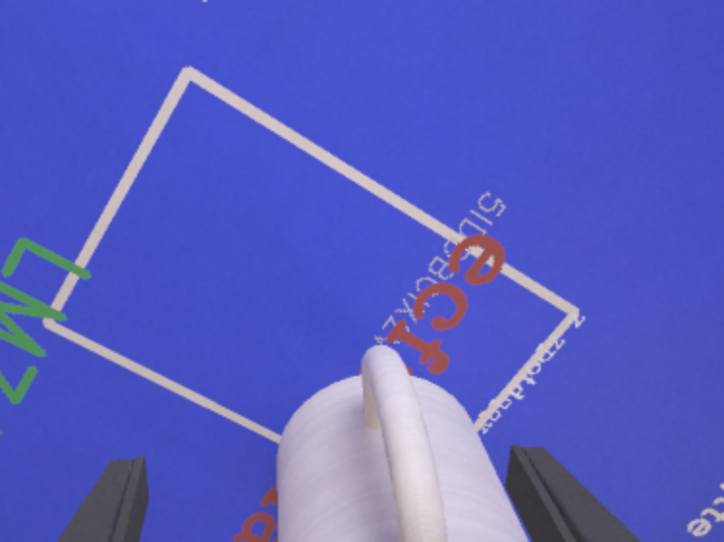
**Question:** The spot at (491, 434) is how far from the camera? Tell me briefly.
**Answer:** Maybe 240 millimetres.

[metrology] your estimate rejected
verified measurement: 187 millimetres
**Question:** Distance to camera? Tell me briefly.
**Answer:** That's 187 millimetres.

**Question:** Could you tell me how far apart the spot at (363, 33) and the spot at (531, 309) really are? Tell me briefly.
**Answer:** Straight line: 83 millimetres.

